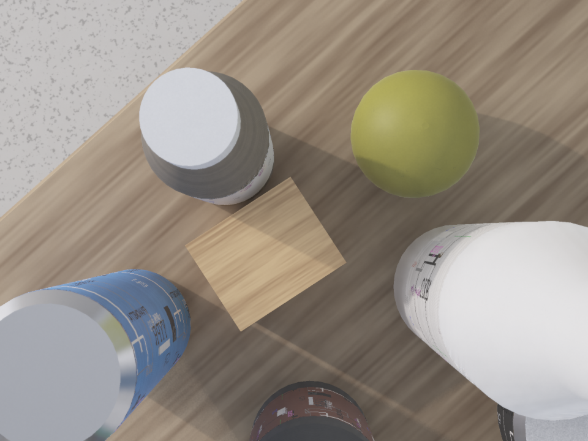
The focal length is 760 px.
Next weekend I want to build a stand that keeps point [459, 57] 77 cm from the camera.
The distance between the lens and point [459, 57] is 36.9 cm.
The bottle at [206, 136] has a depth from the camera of 23.2 cm.
